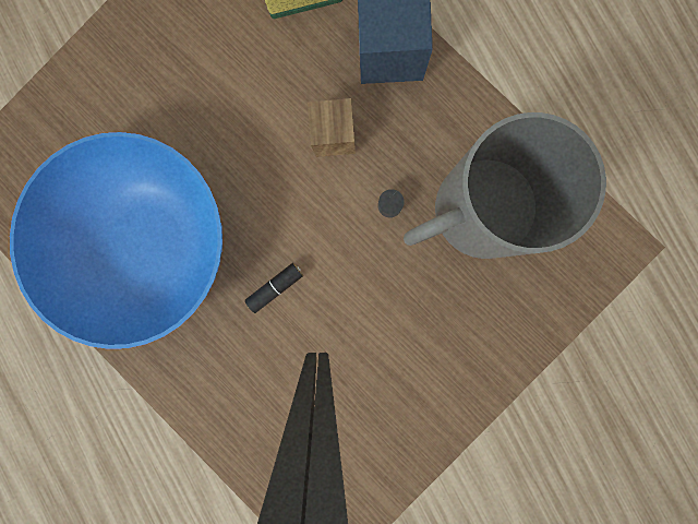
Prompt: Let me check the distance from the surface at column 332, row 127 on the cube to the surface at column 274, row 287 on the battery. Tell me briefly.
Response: Just about 133 millimetres.

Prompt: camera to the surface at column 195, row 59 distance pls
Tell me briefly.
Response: About 366 millimetres.

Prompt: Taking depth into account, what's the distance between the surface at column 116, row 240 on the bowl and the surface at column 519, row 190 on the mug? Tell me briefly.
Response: Just about 336 millimetres.

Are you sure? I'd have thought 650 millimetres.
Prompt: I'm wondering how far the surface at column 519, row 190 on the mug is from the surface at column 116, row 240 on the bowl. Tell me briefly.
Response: Estimated: 336 millimetres.

